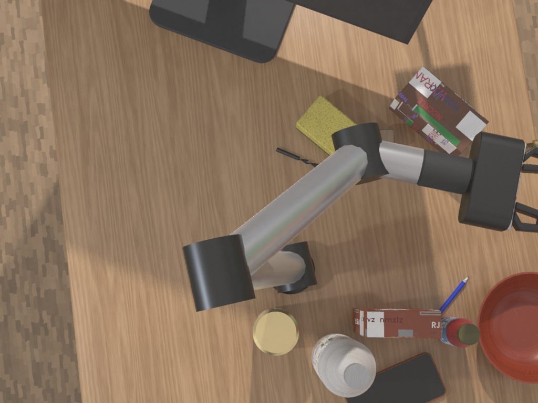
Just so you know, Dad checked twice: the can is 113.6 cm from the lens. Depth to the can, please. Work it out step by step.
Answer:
Depth ≈ 113.6 cm (given)
There's nothing to calculate: the depth is 113.6 cm.
